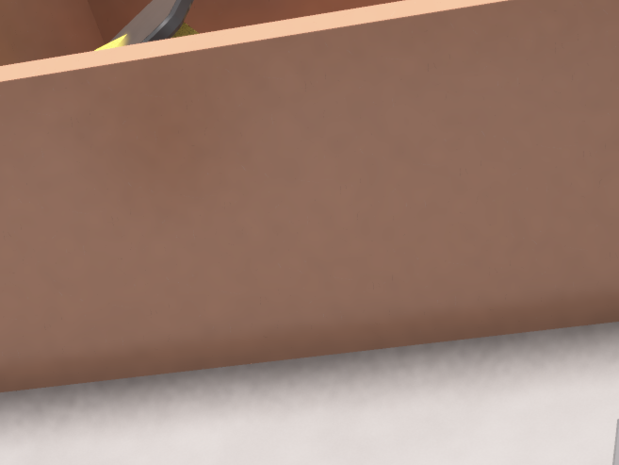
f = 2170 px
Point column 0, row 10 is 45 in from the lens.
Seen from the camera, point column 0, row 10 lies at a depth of 45 in.
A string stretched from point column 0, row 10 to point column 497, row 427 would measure 15 in.
